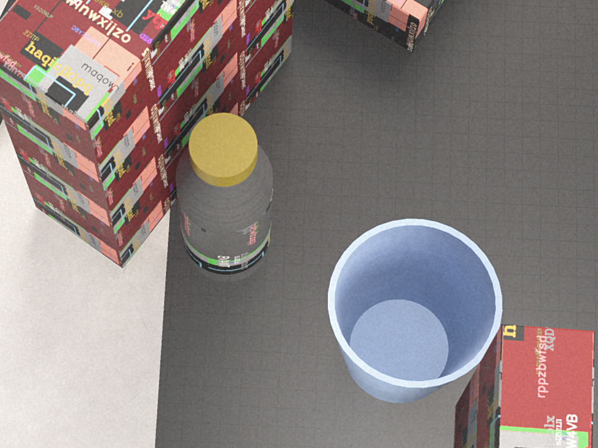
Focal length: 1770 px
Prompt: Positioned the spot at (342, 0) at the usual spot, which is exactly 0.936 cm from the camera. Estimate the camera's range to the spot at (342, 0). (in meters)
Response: About 0.936 m, going by the photo. Is 0.936 cm a typo?

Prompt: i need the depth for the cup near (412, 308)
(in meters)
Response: ~0.897 m

